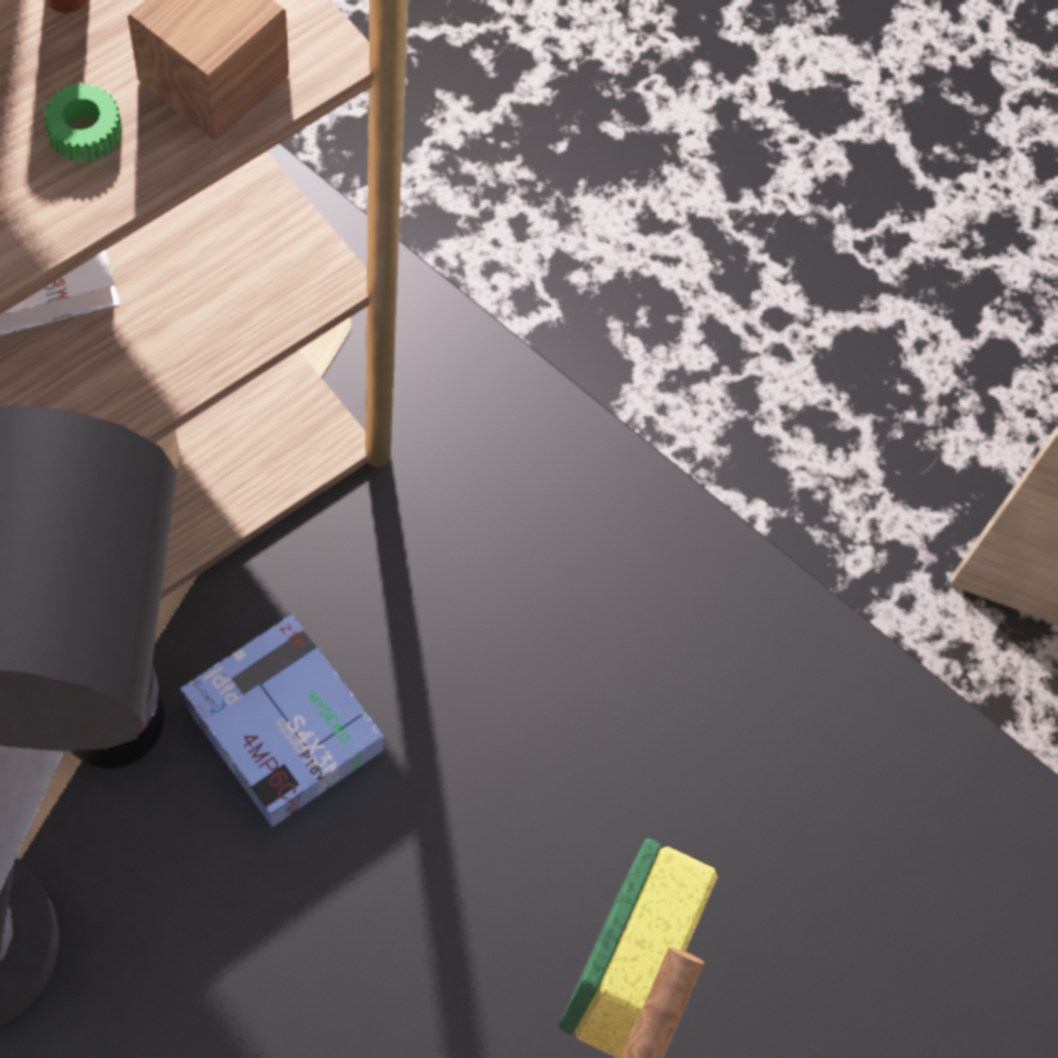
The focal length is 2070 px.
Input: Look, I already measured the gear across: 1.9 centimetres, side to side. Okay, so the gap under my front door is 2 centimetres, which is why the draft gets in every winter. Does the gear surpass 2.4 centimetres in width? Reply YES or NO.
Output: NO.
